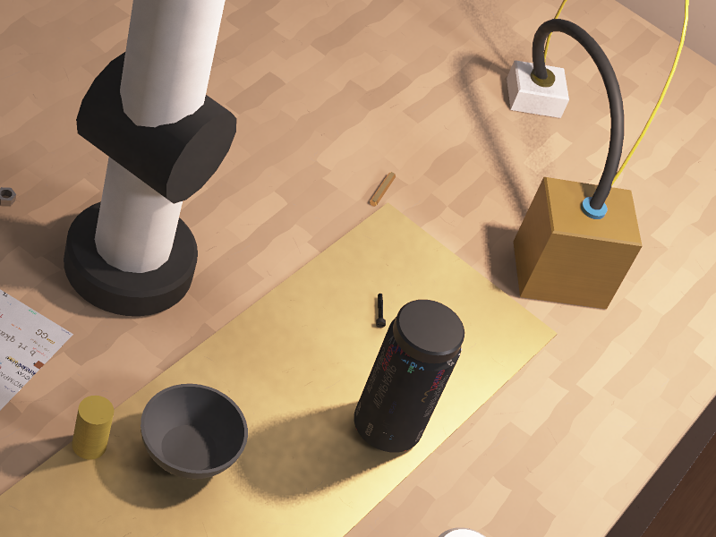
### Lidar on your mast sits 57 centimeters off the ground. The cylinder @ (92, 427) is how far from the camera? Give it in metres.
approximately 1.27 meters

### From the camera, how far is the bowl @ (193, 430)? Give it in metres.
approximately 1.34 meters

